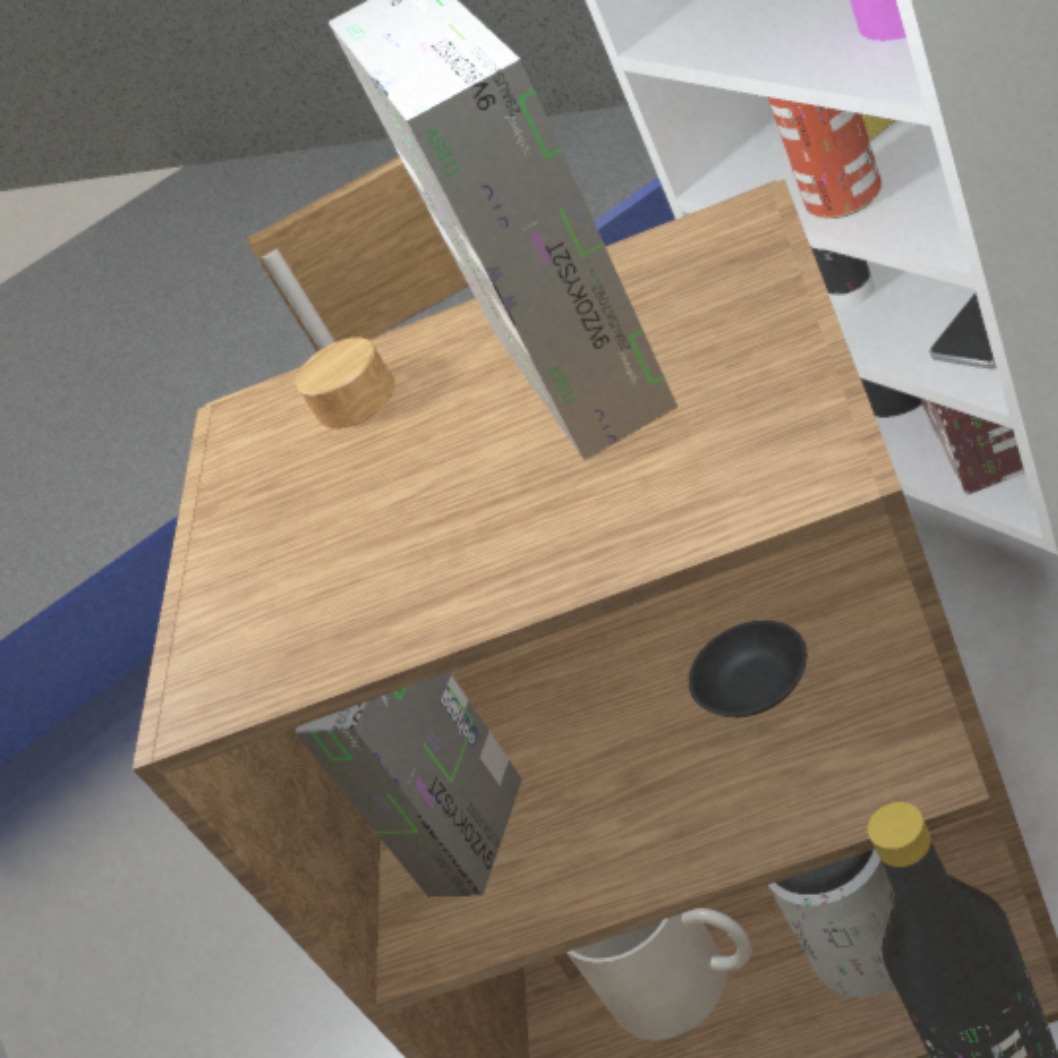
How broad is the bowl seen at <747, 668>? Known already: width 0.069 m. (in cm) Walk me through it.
Physical span: about 6.9 cm (given)
There's nothing to calculate: the width is 6.9 cm.
